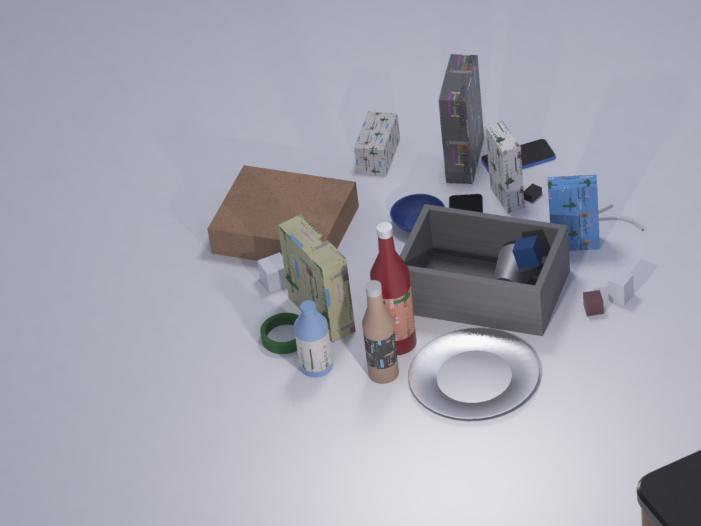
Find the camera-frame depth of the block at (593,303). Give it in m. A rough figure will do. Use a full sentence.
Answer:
Along the camera's viewing axis, the block at (593,303) is 5.1 m out.
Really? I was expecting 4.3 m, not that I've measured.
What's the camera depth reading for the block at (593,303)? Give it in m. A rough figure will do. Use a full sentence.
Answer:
The distance between the lens and the block at (593,303) is 5.1 m.
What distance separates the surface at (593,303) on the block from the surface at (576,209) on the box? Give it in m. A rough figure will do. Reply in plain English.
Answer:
Straight-line distance, the surface at (593,303) on the block to the surface at (576,209) on the box: 0.2 m.
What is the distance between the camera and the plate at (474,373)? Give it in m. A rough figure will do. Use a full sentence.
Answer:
In camera coordinates, the plate at (474,373) has a depth of 5 m.
